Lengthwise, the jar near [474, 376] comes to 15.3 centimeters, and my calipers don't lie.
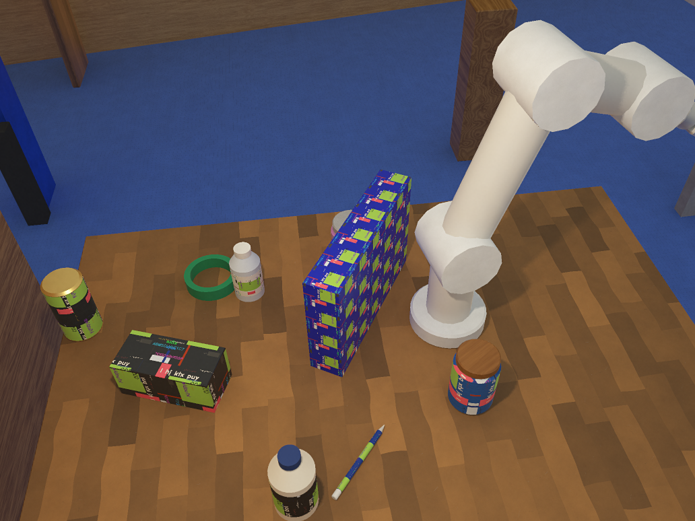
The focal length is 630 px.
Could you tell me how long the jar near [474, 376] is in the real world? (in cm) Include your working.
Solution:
Actual size: about 15.3 cm (from the question)
There's nothing to calculate: the length is 15.3 cm.
